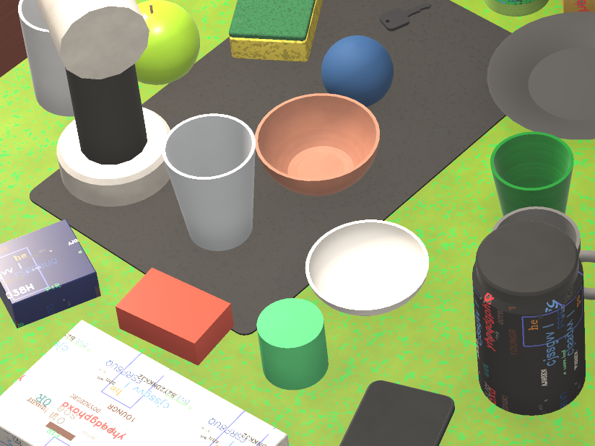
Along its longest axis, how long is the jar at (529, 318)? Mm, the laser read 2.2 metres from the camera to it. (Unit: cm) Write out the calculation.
Depth ≈ 220.0 cm (from the question)
Endpoints: (525, 221), (533, 415)
Span in the image = √((533 - 525)² + (415 - 221)²) = 194 px
Focal length ≈ 2840 px
Real span = depth × span in the image / focal length = 220.0 × 194 / 2840 = 15.0 cm
